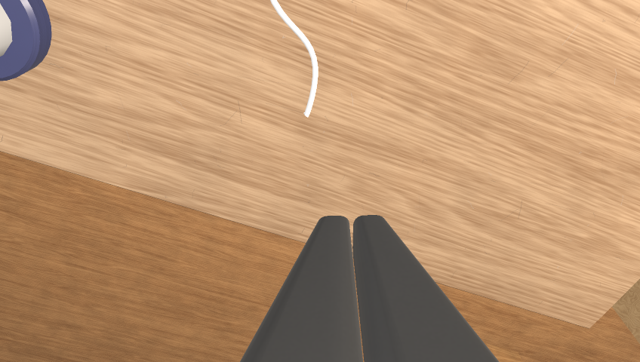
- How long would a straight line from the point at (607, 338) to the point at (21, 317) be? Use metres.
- 1.934 metres
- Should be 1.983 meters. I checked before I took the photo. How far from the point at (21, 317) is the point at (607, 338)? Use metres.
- 1.983 metres
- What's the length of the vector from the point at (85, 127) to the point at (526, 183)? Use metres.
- 0.403 metres
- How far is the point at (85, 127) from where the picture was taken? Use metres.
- 0.392 metres
